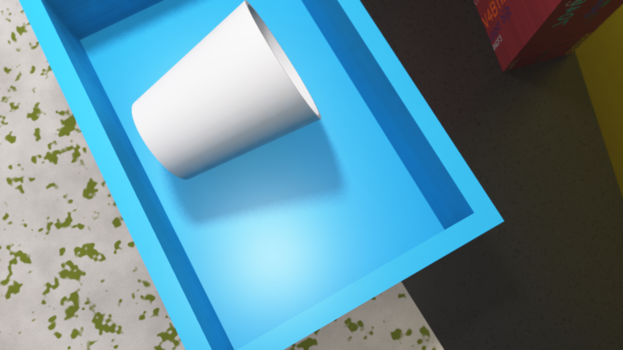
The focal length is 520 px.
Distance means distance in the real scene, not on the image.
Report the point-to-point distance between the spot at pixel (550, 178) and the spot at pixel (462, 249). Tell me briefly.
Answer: Just about 3.5 inches.
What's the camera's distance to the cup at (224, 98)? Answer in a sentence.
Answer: I'd estimate 12.3 inches.
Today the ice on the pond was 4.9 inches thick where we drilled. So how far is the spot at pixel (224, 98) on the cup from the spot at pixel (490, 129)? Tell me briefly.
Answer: Around 8.5 inches.
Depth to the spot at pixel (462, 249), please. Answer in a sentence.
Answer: It's about 15.3 inches away.
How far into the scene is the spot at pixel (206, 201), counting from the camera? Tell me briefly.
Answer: Roughly 15.4 inches.
